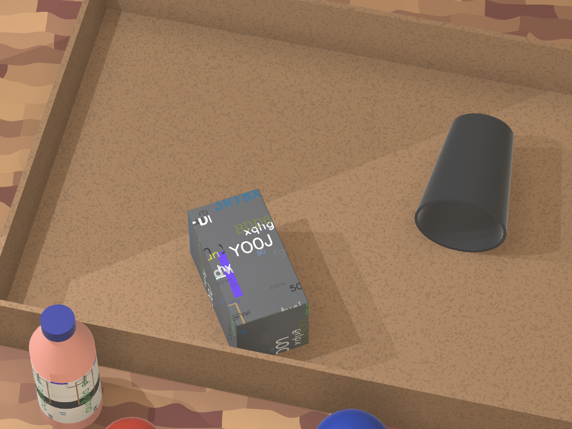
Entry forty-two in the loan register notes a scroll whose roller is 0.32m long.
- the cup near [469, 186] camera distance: 2.31m
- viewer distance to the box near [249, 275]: 2.27m
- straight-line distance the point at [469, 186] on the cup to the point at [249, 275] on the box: 0.22m
